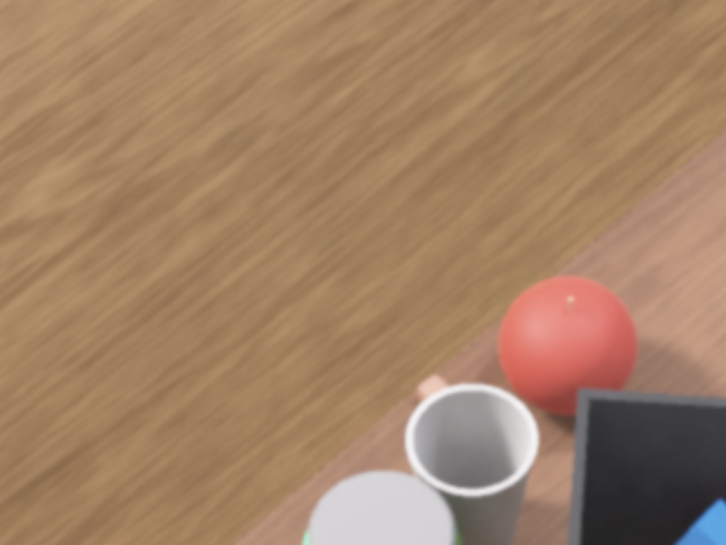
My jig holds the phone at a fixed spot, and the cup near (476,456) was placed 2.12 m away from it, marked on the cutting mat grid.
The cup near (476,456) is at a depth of 2.12 m.
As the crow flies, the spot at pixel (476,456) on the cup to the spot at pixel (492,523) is 0.07 m.
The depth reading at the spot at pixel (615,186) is 3.22 m.
